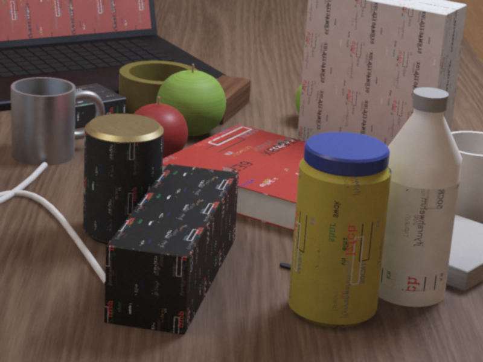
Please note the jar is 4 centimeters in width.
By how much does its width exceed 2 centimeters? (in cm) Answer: 2 centimeters
